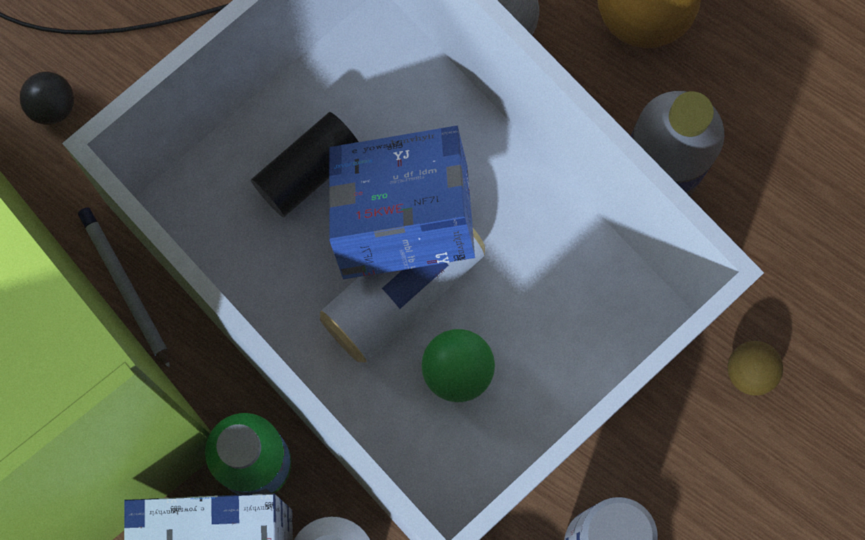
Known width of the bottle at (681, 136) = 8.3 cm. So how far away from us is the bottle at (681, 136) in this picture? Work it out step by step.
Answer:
True size: about 8.3 cm (your figure)
Endpoints: (652, 100), (713, 162)
Apparent size = sqrt((713 - 652)^2 + (162 - 100)^2) = 87 px
Focal length: about 1610 px
Distance from the camera = focal length * true size / apparent size = 1610 * 8.3 / 87 = 153.6 cm
